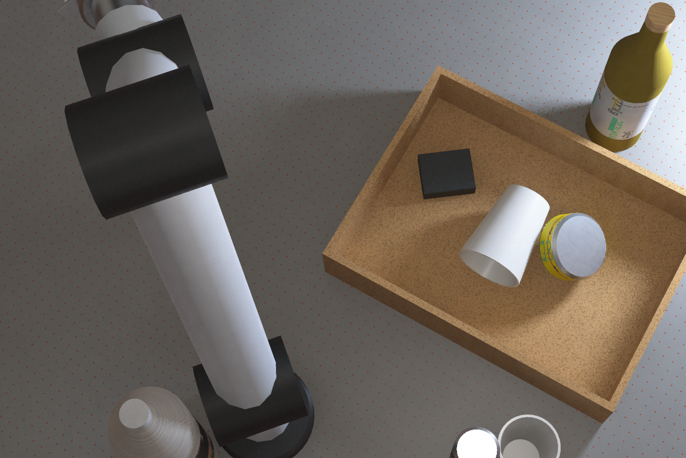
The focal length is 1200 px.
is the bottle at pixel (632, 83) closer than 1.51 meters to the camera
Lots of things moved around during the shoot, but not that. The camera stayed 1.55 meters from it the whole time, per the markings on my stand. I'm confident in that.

no

